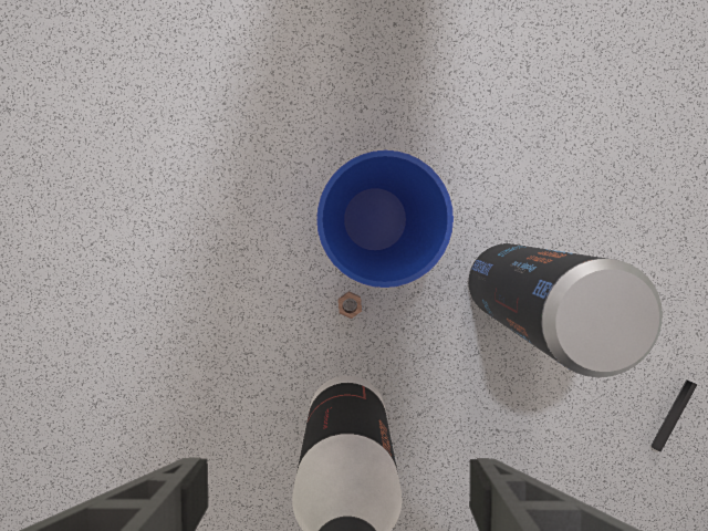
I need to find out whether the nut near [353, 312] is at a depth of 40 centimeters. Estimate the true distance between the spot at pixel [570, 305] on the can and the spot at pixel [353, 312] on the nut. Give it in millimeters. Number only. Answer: 158
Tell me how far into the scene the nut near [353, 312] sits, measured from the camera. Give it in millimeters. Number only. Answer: 326
